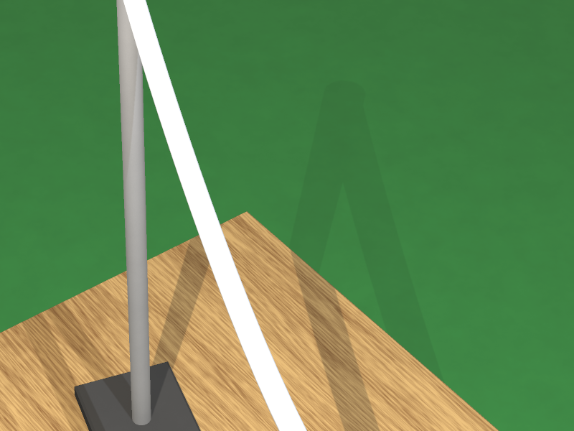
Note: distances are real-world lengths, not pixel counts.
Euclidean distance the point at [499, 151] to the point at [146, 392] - 166.7 cm
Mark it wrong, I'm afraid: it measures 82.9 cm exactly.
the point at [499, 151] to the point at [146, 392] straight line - 82.9 cm
